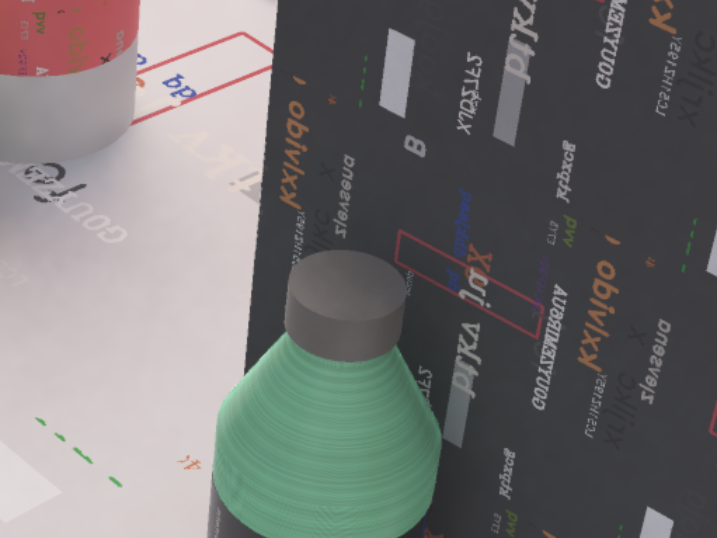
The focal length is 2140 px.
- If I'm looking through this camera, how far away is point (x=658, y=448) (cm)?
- Around 54.2 cm.
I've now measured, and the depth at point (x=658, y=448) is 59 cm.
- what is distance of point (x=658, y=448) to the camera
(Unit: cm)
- 59 cm.
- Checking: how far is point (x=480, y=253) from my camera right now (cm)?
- Around 60.1 cm.
